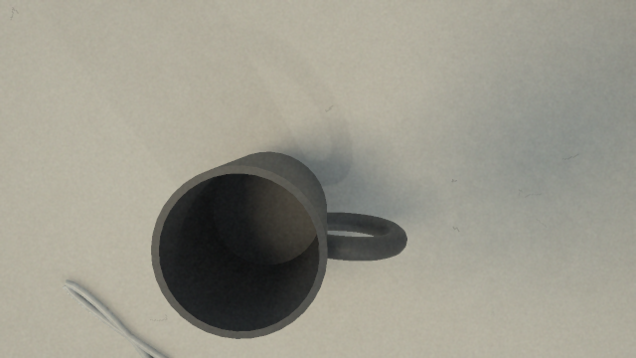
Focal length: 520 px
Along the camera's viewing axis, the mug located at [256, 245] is 0.297 m out.
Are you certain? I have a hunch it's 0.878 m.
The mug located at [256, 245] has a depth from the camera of 0.297 m.
